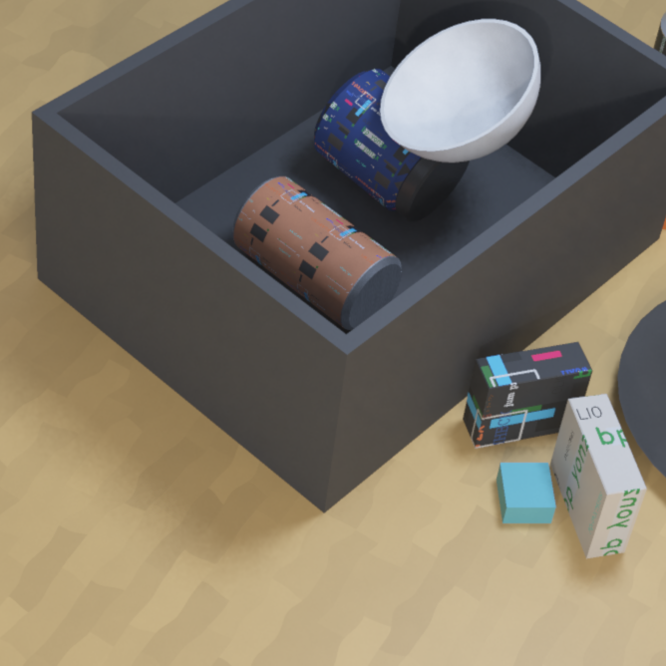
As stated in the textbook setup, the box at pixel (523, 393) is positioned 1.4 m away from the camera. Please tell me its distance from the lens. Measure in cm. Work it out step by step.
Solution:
Distance: about 140.0 cm (your figure)
Answer: 140.0 cm
